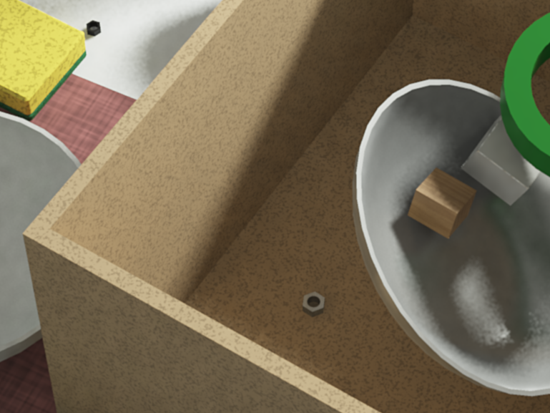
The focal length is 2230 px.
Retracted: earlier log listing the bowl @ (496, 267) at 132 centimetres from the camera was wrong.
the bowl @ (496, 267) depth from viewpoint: 130.4 centimetres
